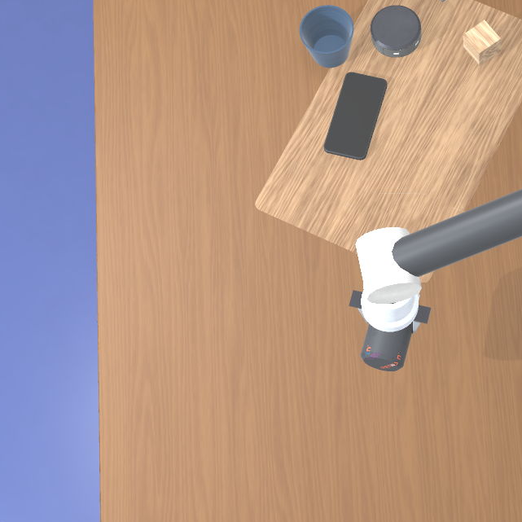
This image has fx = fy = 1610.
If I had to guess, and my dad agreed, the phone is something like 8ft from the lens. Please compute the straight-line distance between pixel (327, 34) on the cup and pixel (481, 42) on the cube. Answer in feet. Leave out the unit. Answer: 1
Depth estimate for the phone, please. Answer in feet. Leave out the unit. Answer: 9
